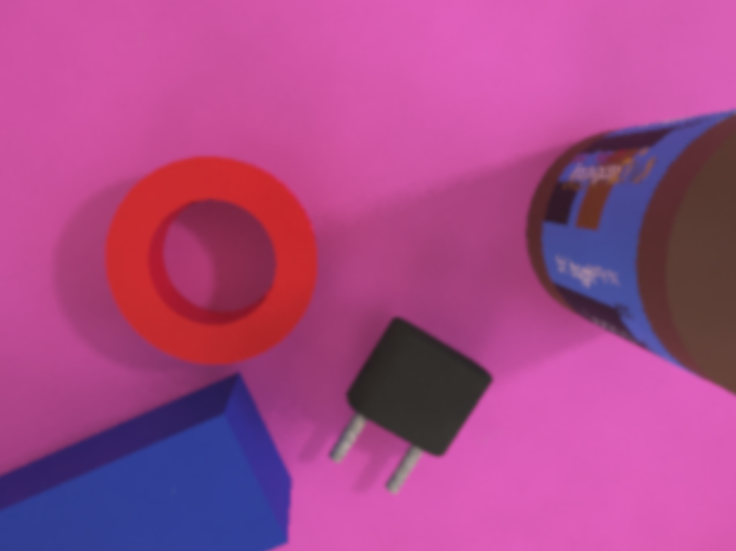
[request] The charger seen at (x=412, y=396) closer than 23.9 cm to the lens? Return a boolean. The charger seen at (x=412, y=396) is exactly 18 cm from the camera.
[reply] True.
